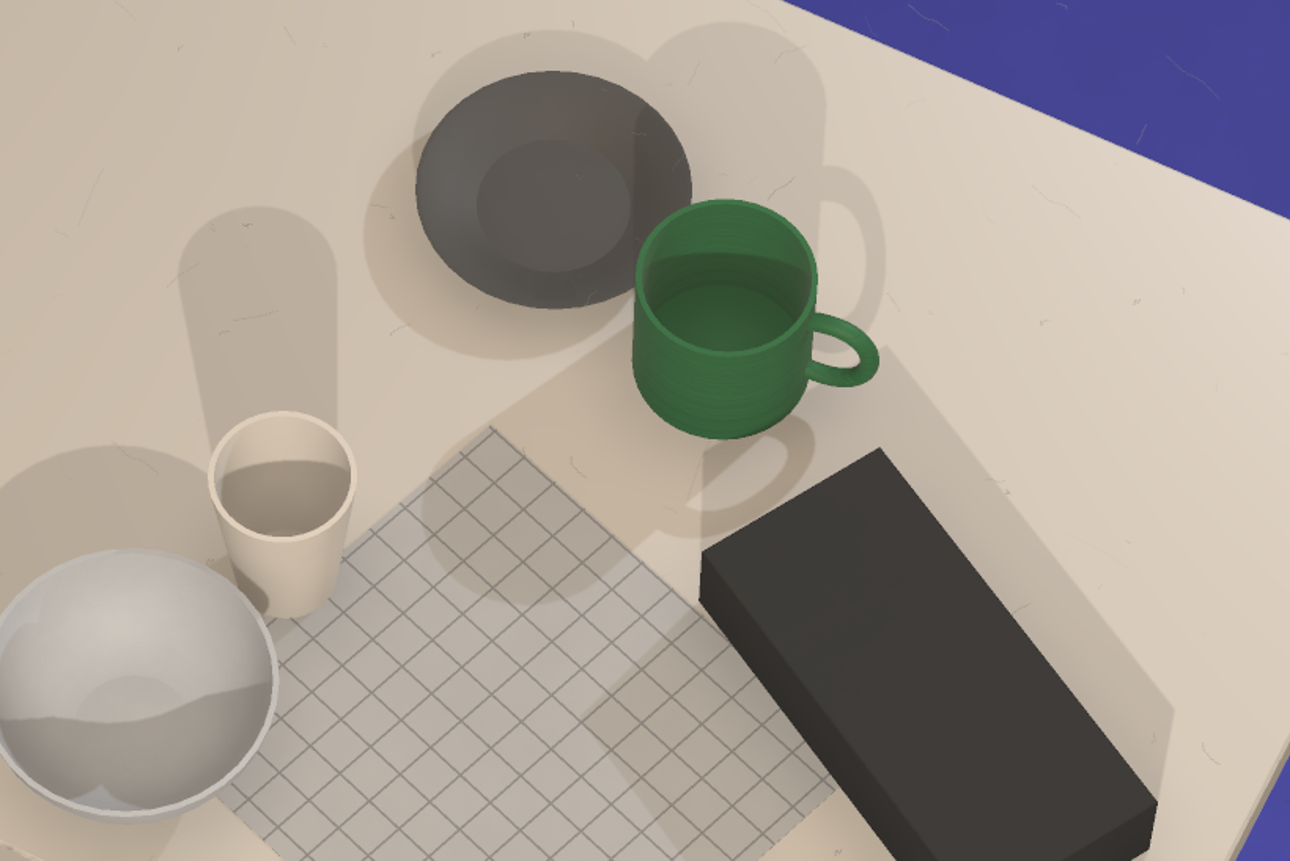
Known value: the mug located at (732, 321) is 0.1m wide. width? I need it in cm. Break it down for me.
Real size = 10.0 cm, as given
There's nothing to calculate: the width is 10.0 cm.
